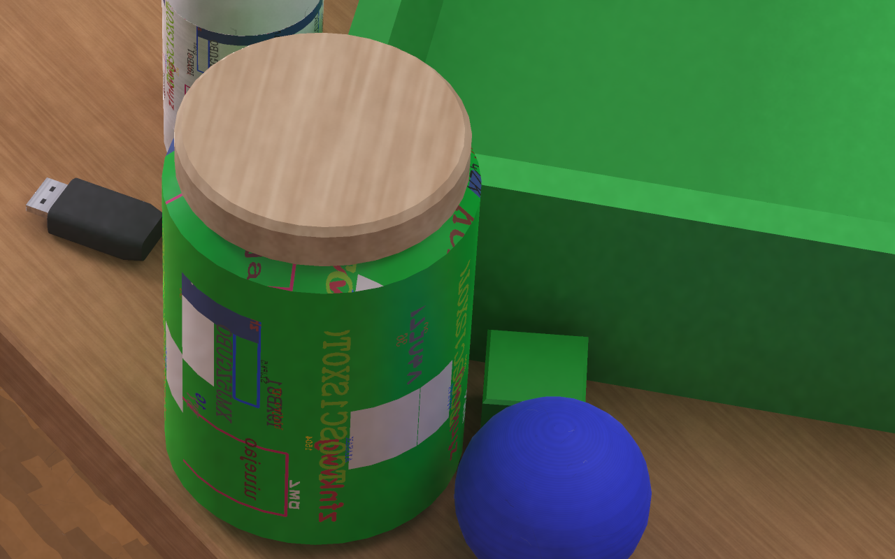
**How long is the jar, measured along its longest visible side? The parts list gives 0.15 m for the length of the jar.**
0.15 m

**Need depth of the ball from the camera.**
approximately 1.077 m

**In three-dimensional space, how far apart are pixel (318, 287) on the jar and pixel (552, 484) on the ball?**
approximately 0.092 m

